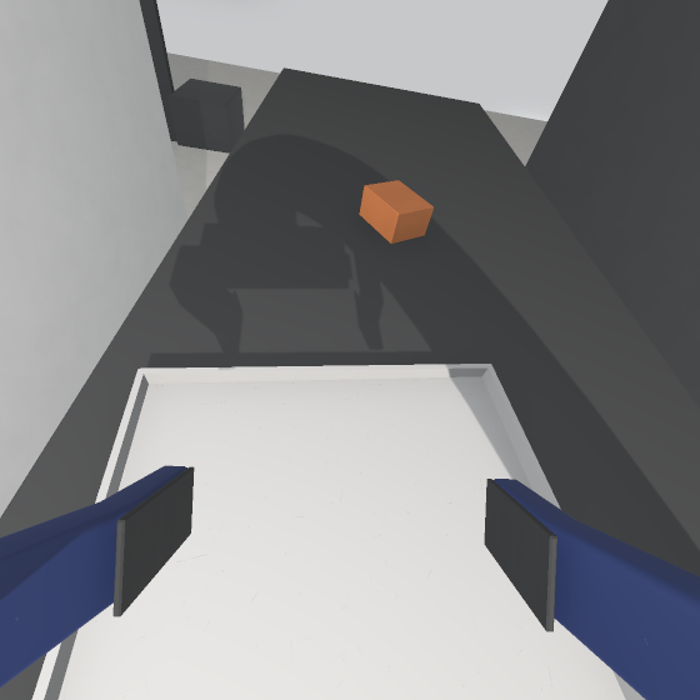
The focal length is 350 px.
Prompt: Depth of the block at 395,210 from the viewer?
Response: 387 mm

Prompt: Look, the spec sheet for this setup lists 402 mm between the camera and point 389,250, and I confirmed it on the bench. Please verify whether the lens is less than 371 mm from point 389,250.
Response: No

